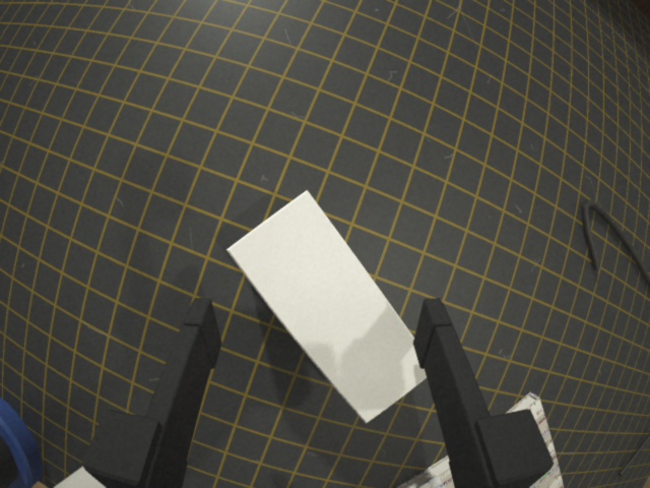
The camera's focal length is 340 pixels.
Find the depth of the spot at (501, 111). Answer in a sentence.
It's 198 mm away.
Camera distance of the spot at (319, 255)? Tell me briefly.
Around 134 mm.
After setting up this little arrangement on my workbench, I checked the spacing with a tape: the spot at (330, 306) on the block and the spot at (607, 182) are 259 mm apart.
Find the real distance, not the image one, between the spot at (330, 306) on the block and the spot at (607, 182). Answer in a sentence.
It comes to 259 mm.
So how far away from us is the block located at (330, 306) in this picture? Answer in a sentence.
It's 134 mm away.
